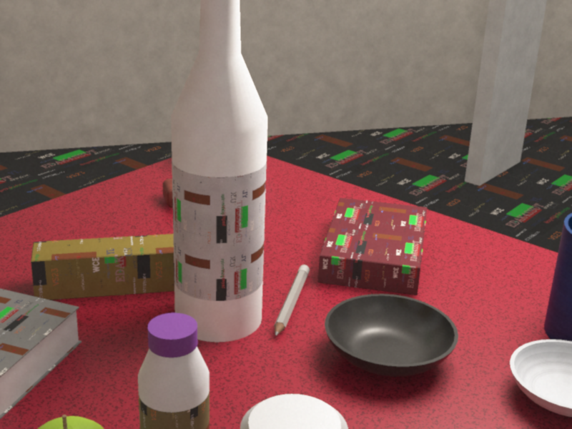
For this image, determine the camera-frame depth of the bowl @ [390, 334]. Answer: 72.4 cm
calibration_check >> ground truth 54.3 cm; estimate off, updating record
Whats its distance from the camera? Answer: 54.3 cm
